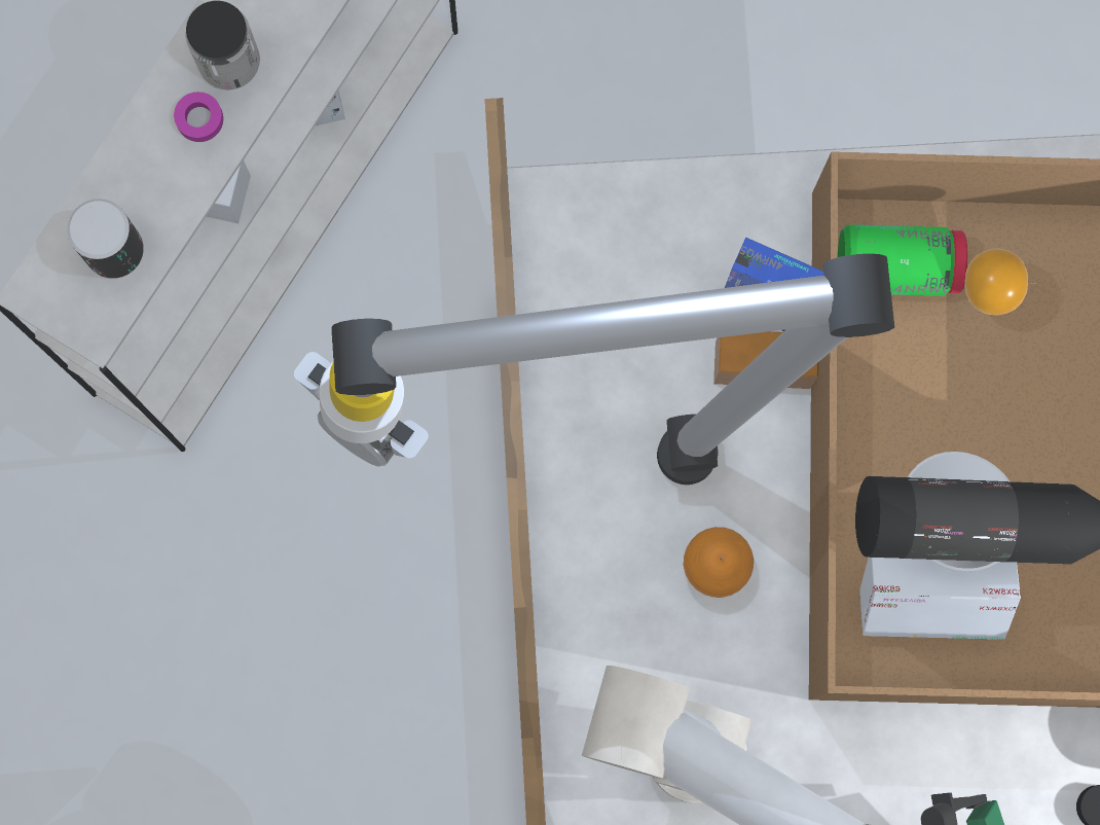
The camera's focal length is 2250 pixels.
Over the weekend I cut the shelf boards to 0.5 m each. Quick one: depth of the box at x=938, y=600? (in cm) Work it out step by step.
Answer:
True size ≈ 17.4 cm
Edges: (860, 596), (1019, 600)
Size in the image = √((1019 - 860)² + (600 - 596)²) = 159 px
Depth = focal length · true size / size in the image = 2250 · 17.4 / 159 = 246.2 cm
